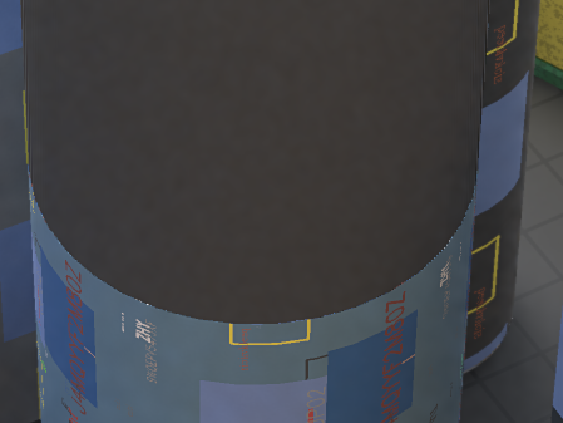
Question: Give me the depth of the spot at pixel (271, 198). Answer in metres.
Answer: 0.71

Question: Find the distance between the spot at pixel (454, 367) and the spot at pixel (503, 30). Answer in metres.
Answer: 0.091

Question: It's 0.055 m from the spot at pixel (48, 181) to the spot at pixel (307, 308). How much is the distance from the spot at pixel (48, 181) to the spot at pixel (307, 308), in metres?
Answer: 0.055

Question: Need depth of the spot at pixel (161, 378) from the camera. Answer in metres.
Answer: 0.751

